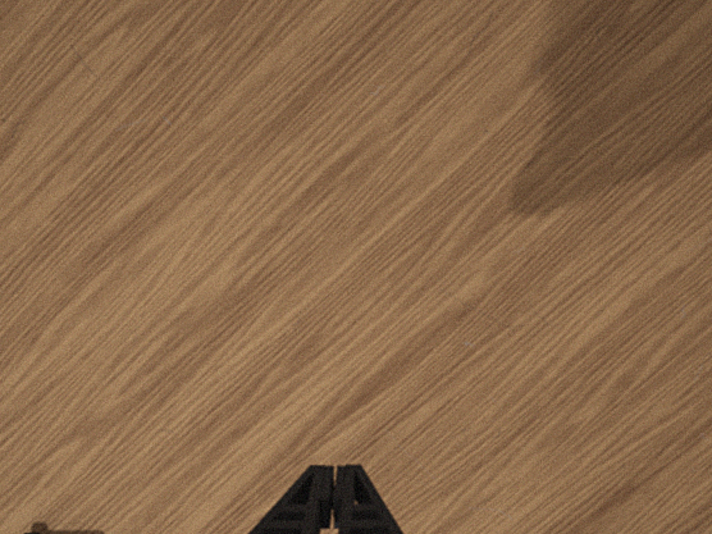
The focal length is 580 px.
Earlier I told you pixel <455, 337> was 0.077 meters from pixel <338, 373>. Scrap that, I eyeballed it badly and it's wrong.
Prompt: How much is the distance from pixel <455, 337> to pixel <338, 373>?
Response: 0.058 meters

